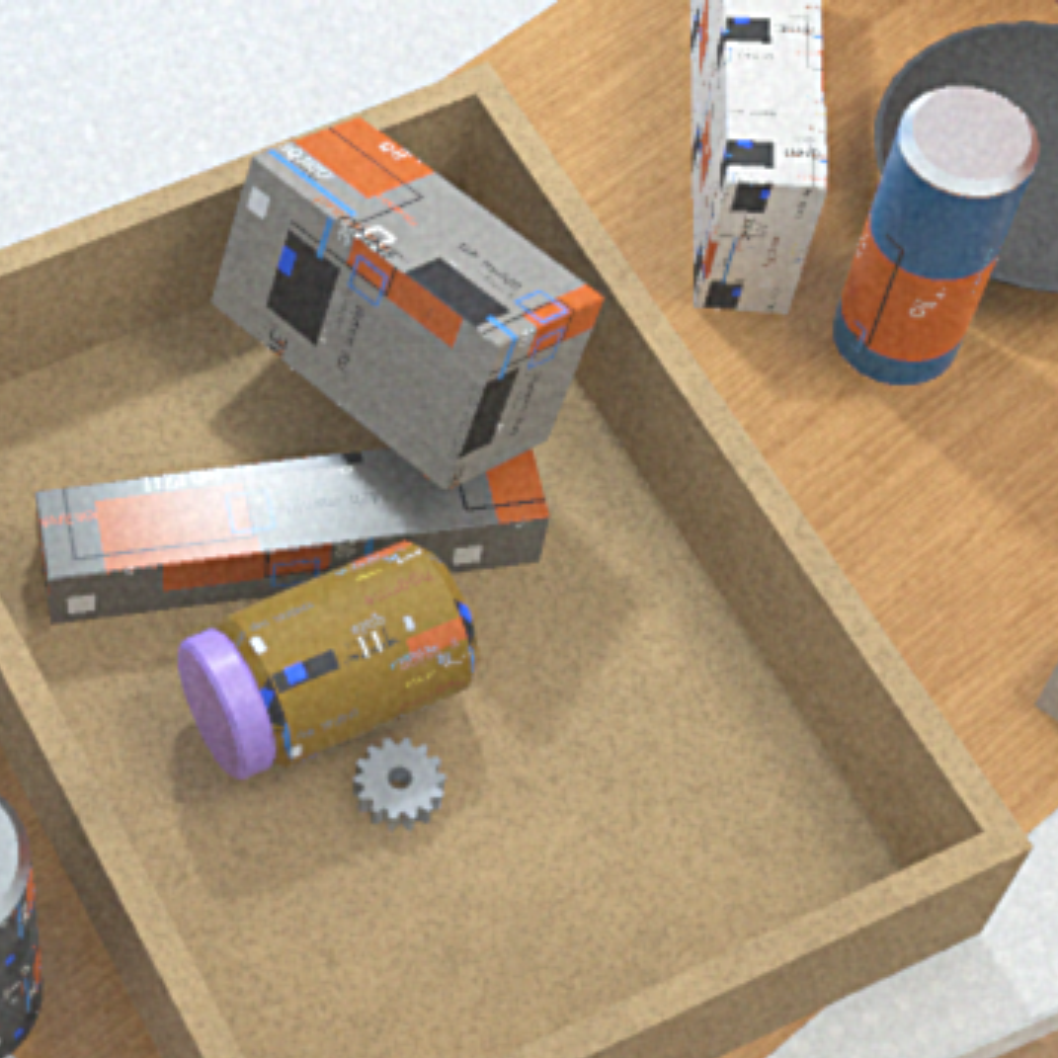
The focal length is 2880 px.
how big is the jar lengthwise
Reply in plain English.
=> It's 11.1 centimetres long.
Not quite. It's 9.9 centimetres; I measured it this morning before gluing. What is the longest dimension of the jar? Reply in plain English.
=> It's 9.9 centimetres long.
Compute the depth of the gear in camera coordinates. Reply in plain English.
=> 97.9 centimetres.
